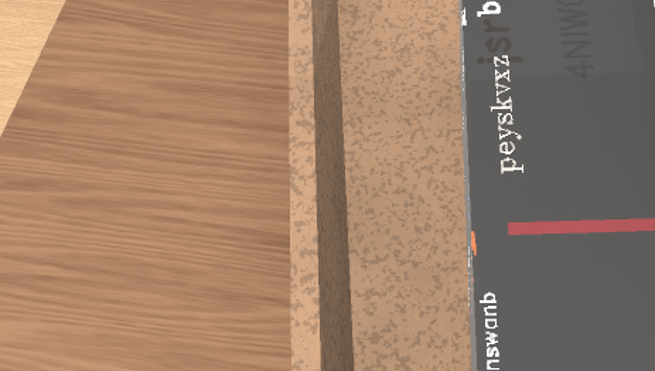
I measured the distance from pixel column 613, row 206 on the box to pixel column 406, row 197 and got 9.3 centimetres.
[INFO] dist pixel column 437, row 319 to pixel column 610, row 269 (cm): 8
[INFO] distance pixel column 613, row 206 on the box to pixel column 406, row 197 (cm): 9.3
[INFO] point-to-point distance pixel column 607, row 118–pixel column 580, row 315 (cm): 4.4
